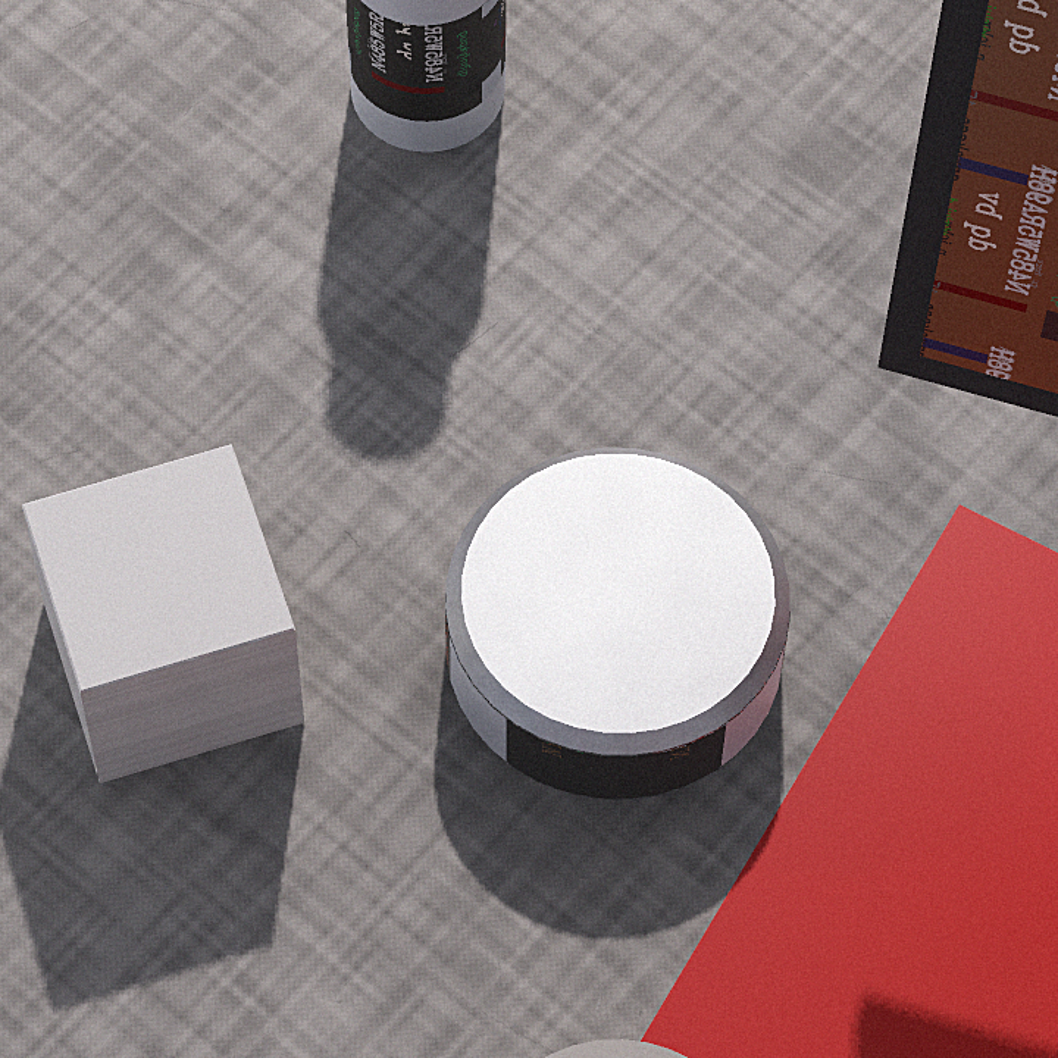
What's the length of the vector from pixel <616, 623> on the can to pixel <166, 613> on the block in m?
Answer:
0.11 m
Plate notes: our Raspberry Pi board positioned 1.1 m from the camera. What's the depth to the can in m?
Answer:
0.952 m
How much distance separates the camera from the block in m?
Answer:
0.936 m
